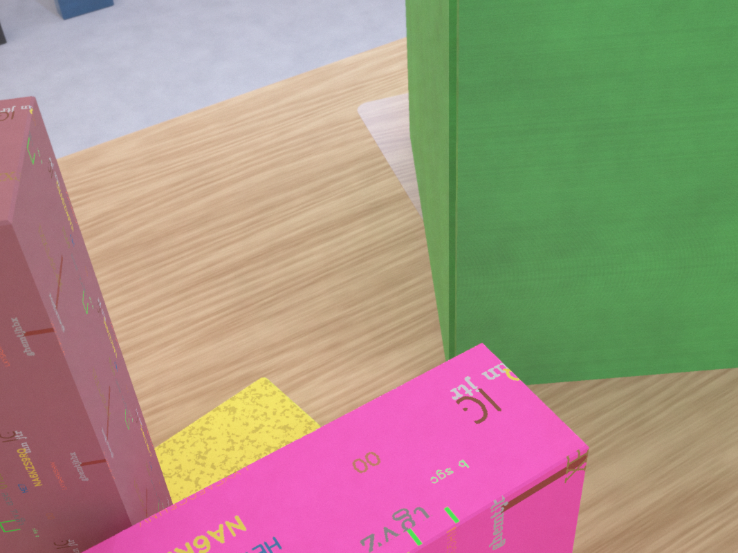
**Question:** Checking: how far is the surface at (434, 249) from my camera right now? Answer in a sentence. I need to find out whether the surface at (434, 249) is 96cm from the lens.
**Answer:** The scene depth at the surface at (434, 249) is 62cm.

